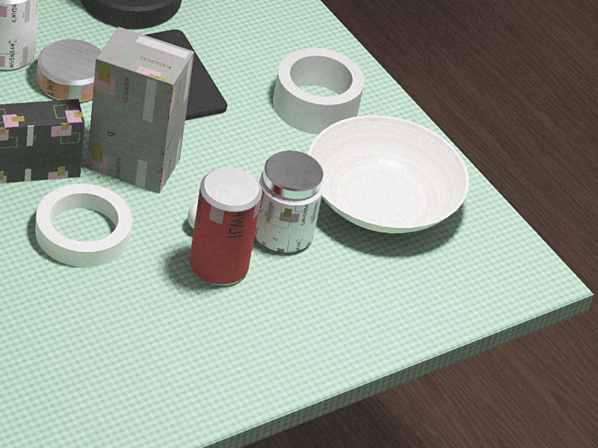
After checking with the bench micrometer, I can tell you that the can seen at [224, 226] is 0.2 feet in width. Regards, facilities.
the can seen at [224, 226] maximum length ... 0.4 feet
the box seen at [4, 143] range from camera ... 6.4 feet
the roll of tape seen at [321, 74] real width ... 0.3 feet
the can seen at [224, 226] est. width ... 0.2 feet
